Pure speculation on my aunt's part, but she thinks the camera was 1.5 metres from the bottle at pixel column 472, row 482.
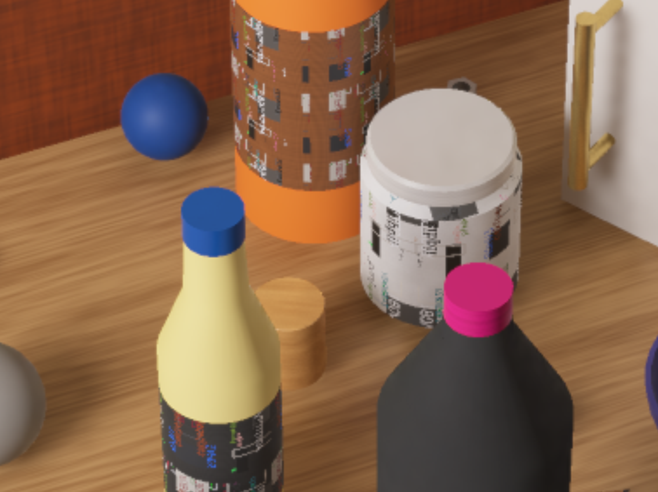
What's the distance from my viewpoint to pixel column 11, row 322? 2.14 metres
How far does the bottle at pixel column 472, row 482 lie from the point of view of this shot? 1.75 metres
